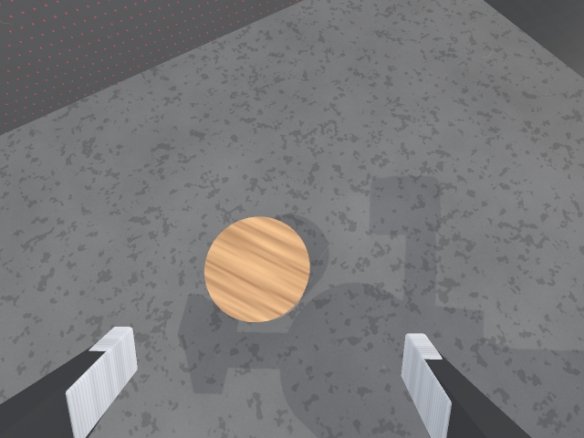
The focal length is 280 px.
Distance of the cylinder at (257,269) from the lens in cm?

11 cm

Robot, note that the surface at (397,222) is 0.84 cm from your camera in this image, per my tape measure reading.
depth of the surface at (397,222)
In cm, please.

That 0.84 cm doesn't fit this picture. I'd estimate 16 cm.

